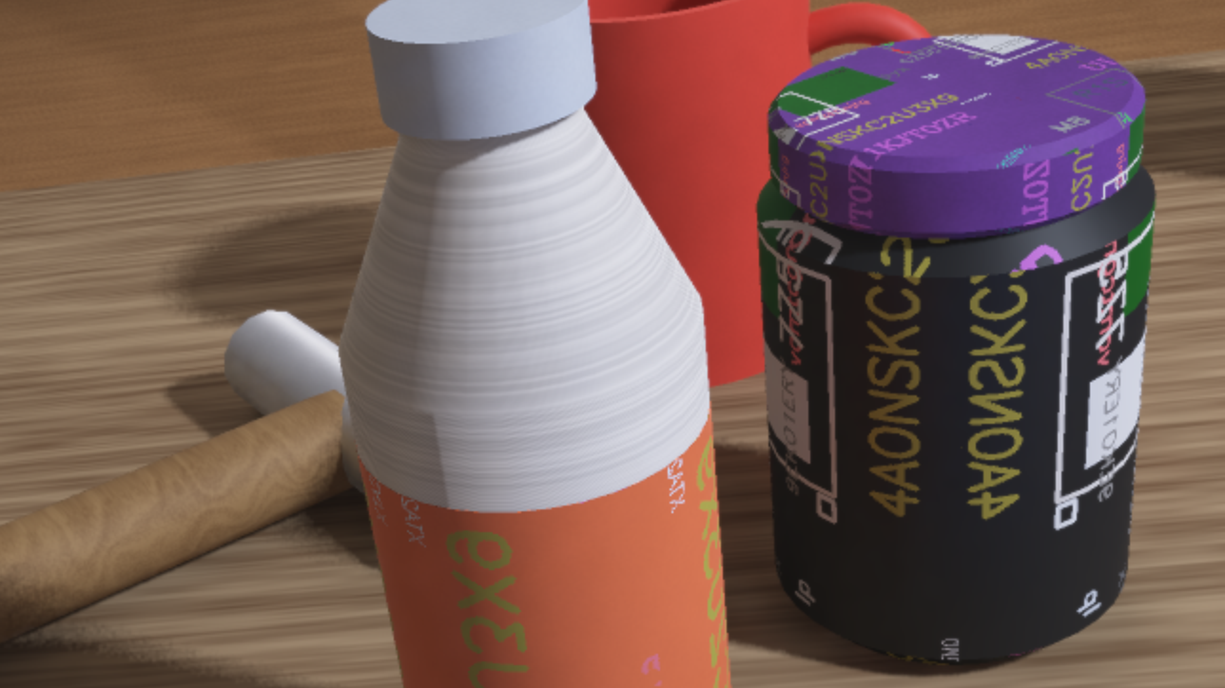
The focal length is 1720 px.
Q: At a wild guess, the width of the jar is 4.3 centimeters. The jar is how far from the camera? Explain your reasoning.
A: True span ~ 6.8 cm
Opposite edges: (765, 349), (1144, 349)
Span in pixels = 1144 - 765 = 379 px
Distance = focal length * true span / span in pixels = 1720 * 6.8 / 379 = 30.9 cm
